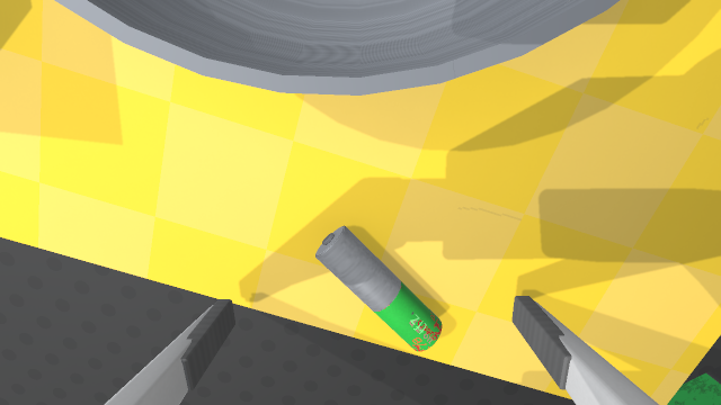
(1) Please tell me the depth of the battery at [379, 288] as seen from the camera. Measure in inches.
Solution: Approximately 3.9 inches.
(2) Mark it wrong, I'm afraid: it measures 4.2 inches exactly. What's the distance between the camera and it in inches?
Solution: From what you told me, 4.2 inches.
